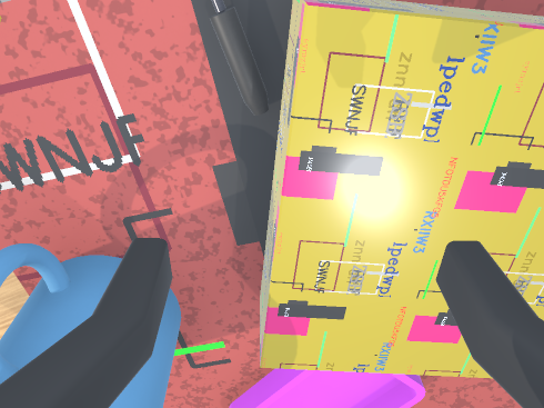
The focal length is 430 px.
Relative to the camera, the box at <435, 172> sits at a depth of 15.5 cm.
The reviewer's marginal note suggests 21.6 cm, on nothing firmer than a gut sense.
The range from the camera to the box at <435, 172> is 15.5 cm.
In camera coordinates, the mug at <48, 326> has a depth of 18.4 cm.
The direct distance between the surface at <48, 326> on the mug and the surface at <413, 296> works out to 15.7 cm.
